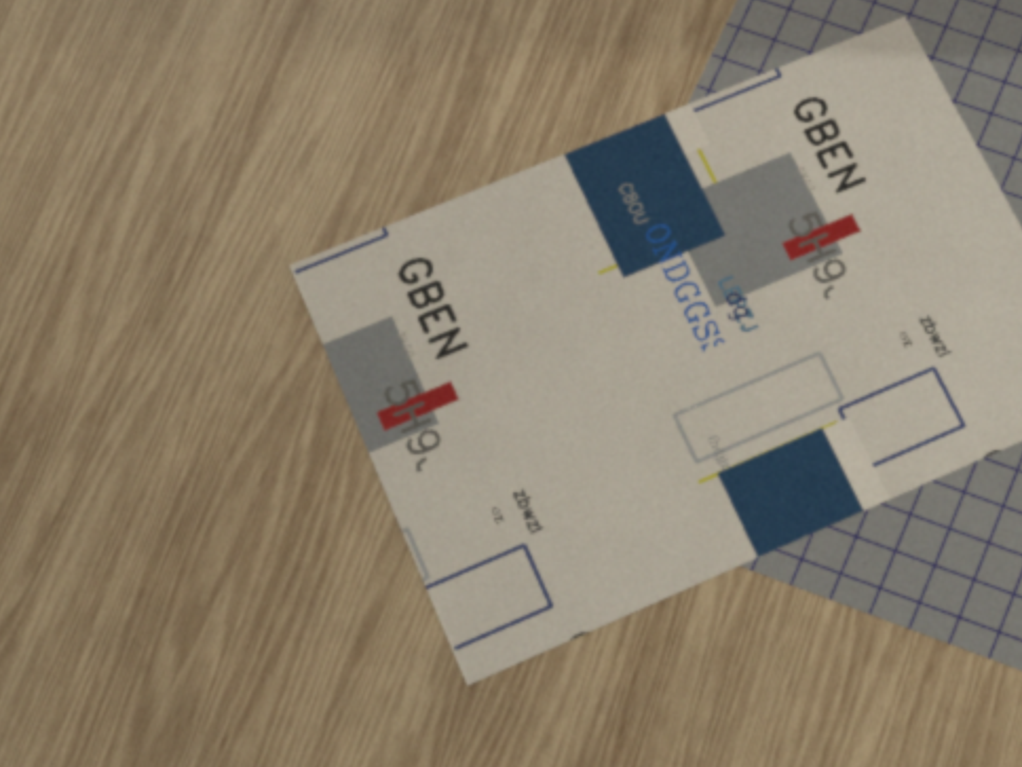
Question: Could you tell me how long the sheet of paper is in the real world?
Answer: 1 ft

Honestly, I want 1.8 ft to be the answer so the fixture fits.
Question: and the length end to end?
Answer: 1 ft

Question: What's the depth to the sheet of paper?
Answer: 4.6 ft

